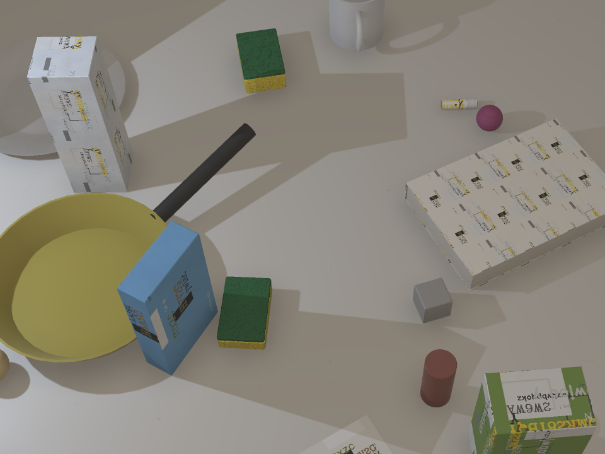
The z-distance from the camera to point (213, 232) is 1.19m.
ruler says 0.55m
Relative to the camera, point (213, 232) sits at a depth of 0.55m.
